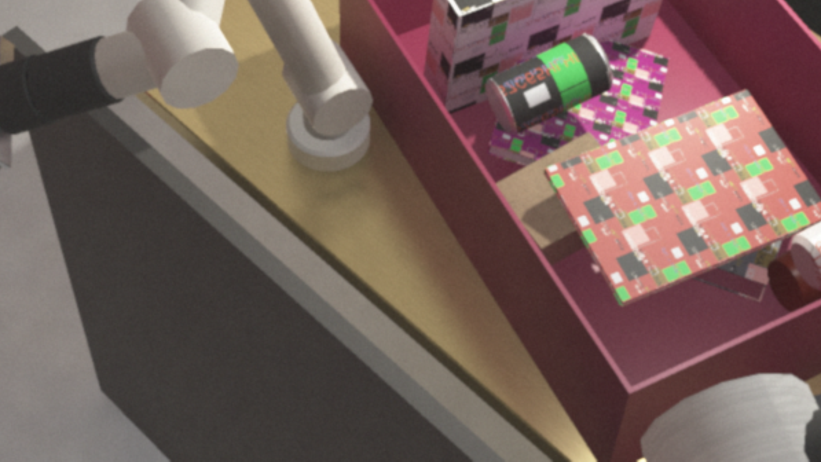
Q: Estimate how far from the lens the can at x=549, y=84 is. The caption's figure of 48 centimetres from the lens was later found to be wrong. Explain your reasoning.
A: Real size ≈ 6.3 cm
Opposite edges: (537, 57), (562, 111)
Size in pixels = √((562 - 537)² + (111 - 57)²) = 60 px
Focal length ≈ 1570 px
Distance = focal length × real size / size in pixels = 1570 × 6.3 / 60 = 164.8 cm
